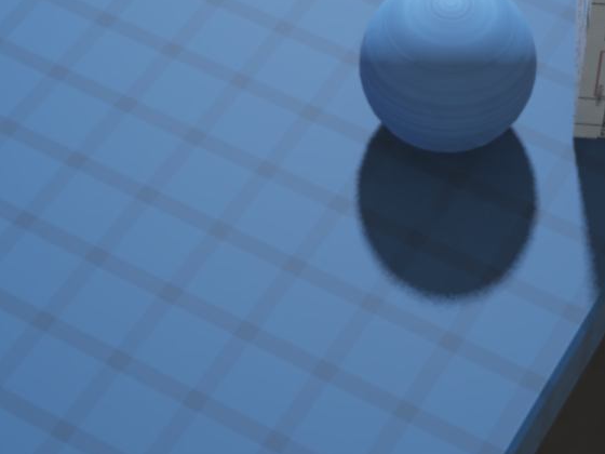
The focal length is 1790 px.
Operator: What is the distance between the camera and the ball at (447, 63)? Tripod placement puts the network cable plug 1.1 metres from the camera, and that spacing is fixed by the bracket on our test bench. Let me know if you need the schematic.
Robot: approx. 0.503 metres
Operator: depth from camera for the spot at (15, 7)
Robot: approx. 0.584 metres
